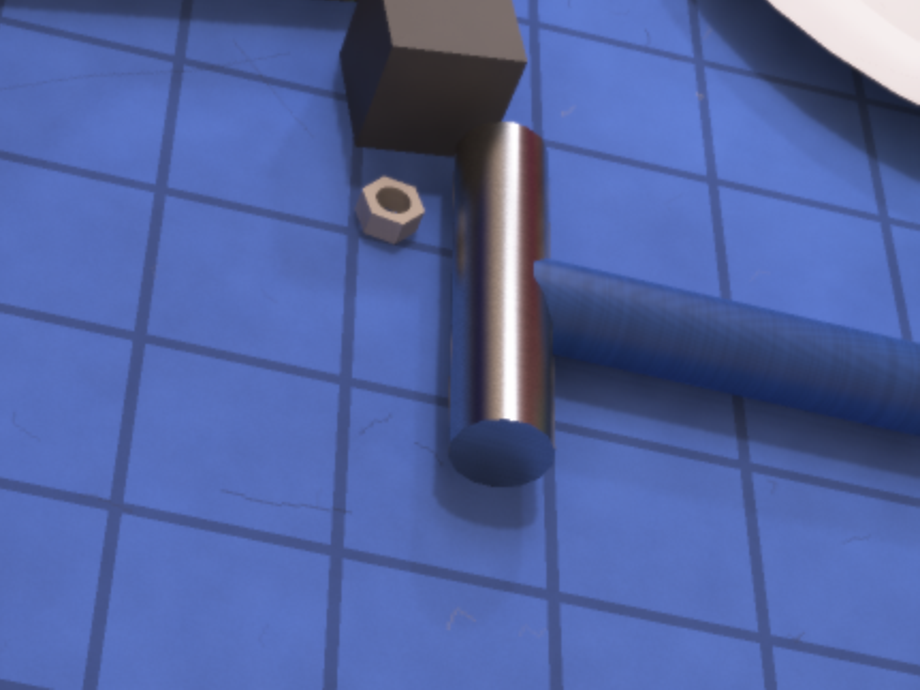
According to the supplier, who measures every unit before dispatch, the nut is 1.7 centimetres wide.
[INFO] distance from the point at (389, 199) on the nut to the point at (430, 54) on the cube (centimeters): 4.2
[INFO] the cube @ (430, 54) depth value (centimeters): 62.3
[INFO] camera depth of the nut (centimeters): 62.9
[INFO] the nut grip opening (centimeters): 1.7
